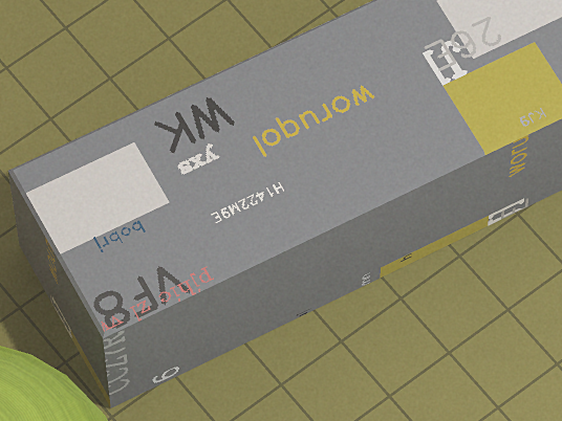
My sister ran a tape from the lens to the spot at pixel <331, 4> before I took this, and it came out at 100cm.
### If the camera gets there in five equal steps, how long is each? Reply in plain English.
Going by the figure you gave, it's 20cm.

